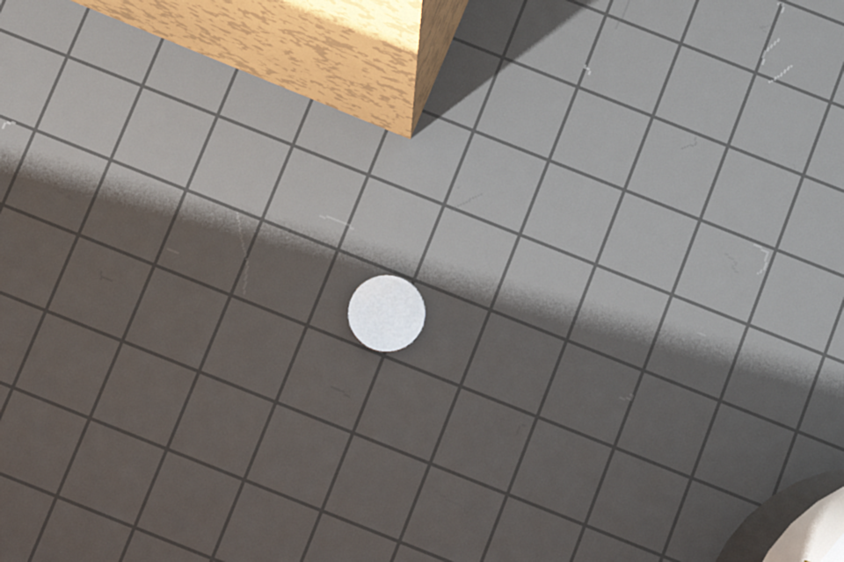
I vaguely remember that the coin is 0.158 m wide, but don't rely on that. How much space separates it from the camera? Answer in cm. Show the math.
Actual size ≈ 1.9 cm
Edges: (347, 313), (425, 313)
Apparent size = 425 - 347 = 78 px
Focal length ≈ 1490 px
Depth = focal length × actual size / apparent size = 1490 × 1.9 / 78 = 36.3 cm
